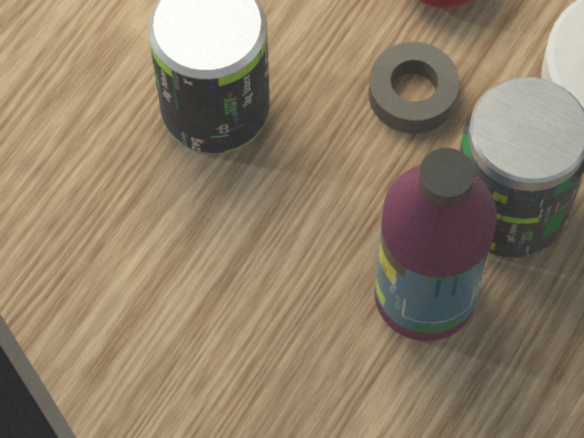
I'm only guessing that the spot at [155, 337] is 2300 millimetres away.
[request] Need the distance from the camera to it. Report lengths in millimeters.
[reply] 1069 millimetres.
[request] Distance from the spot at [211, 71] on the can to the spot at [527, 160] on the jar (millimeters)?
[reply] 199 millimetres.
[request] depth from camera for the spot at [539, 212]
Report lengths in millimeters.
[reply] 1023 millimetres.
